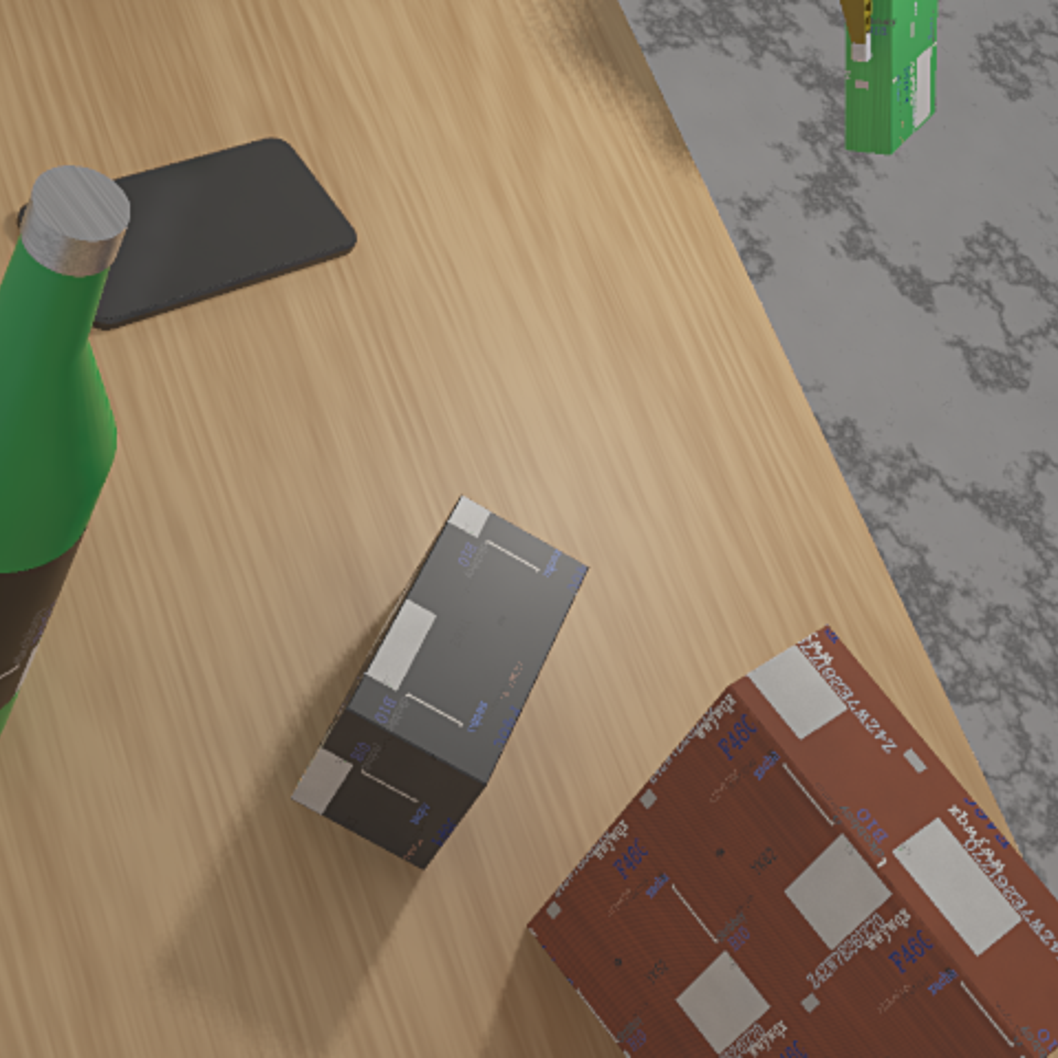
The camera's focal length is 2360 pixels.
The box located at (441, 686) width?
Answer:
6.5 centimeters.
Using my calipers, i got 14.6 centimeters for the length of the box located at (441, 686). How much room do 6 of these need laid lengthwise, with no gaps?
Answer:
87.6 centimeters.
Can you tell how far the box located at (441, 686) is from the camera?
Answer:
95.7 centimeters.
